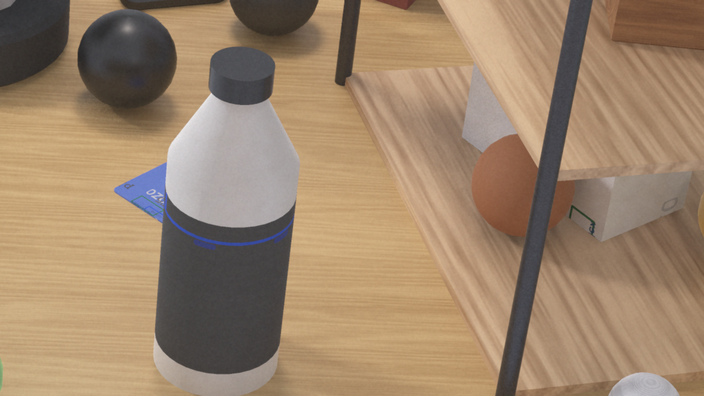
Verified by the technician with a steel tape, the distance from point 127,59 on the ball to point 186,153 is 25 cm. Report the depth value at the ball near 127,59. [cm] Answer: 129.8 cm
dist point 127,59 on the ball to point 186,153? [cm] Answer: 25 cm
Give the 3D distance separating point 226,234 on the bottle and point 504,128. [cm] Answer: 28.9 cm
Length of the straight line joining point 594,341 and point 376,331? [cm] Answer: 11.9 cm
